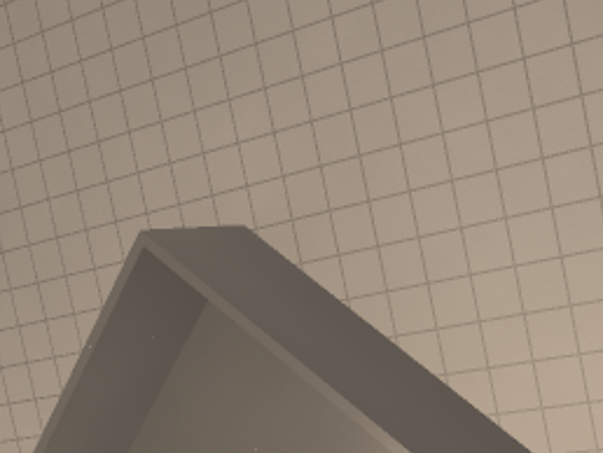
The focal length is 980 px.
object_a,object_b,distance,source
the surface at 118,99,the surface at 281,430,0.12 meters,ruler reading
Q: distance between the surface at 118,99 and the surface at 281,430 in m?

0.12 meters.

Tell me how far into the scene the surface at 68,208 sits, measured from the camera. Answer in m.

0.346 meters.

